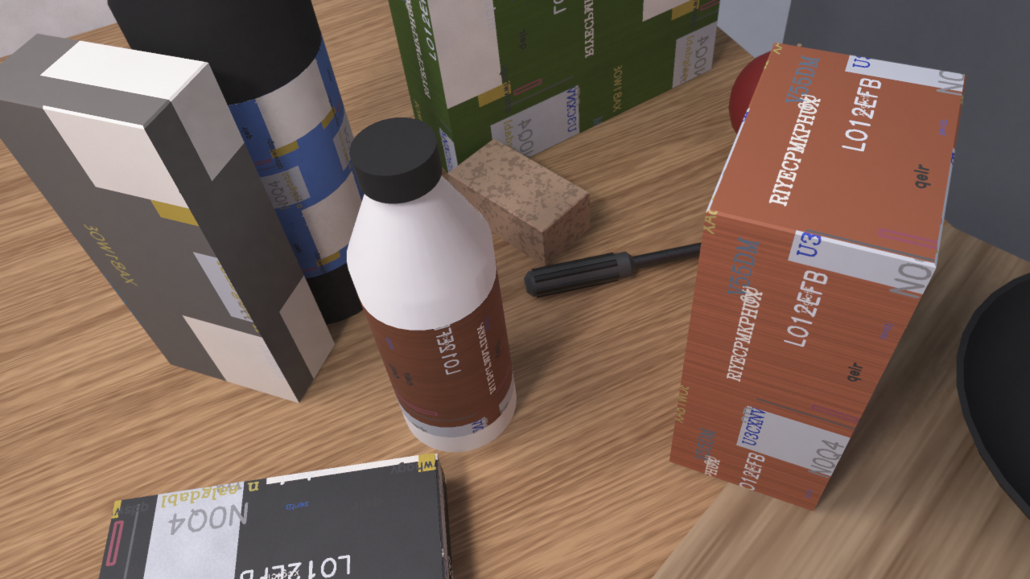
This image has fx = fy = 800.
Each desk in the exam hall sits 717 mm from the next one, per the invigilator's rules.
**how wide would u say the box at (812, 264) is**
The physical width of the box at (812, 264) comes out to 65 mm.

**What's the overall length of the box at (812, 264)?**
The overall length of the box at (812, 264) works out to 187 mm.

